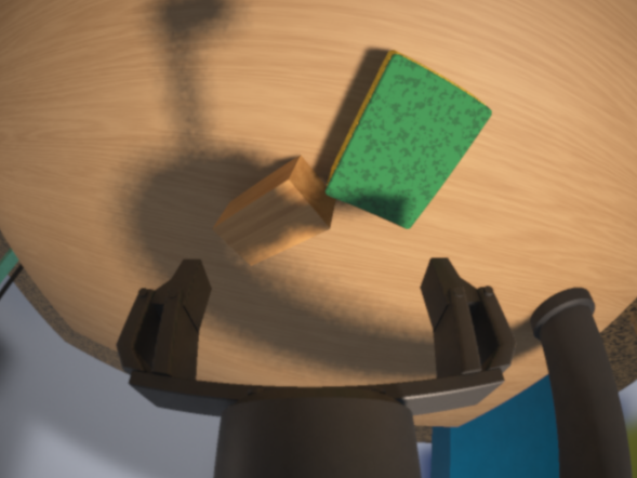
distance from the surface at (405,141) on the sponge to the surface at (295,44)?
roughly 9.1cm
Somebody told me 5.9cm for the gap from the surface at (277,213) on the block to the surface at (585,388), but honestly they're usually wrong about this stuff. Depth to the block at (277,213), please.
roughly 20.2cm
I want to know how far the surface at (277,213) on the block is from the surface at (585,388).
roughly 32.1cm
